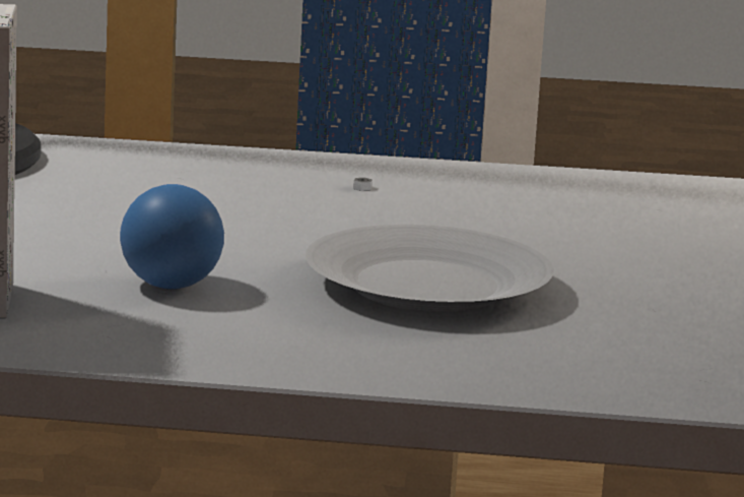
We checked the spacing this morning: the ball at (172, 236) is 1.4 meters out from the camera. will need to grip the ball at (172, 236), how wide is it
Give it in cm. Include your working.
Depth ~ 140.0 cm (as stated)
Edge pixels: (120, 236), (223, 236)
Size in pixels = 223 - 120 = 103 px
Focal length ~ 2250 px
Real size = depth * size in pixels / focal length = 140.0 * 103 / 2250 = 6.4 cm
